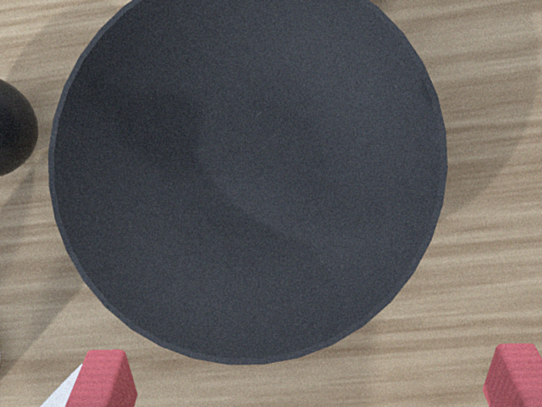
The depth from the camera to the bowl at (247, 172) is 10.7 inches.
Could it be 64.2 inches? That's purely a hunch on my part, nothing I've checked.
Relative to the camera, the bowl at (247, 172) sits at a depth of 10.7 inches.
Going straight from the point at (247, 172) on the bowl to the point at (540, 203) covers 6.2 inches.
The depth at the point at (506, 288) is 10.1 inches.
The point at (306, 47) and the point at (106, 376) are 7.6 inches apart.
